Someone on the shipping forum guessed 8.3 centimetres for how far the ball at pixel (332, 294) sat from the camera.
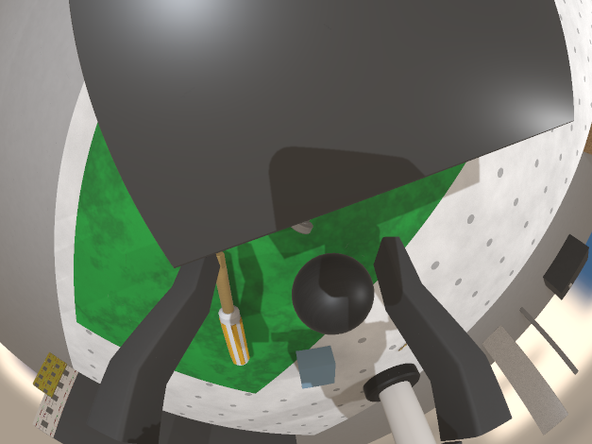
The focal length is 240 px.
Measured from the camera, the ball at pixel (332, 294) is 13.3 centimetres away.
